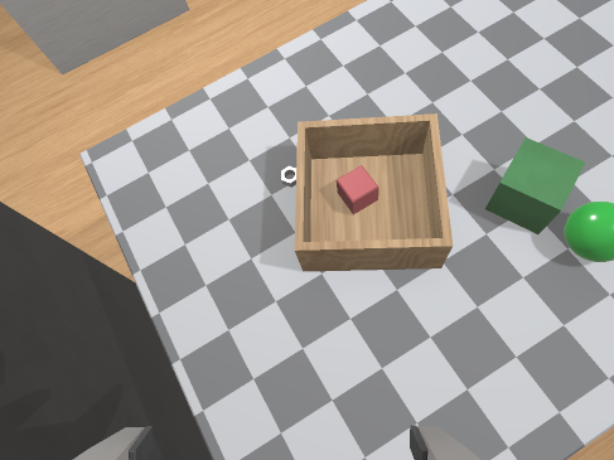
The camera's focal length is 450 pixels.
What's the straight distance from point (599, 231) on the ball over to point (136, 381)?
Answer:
60.5 cm
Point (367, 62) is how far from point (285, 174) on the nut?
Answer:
18.6 cm
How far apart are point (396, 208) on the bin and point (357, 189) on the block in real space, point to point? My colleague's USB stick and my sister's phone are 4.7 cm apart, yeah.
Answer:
5.2 cm
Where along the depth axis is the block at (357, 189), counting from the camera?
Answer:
45.3 cm
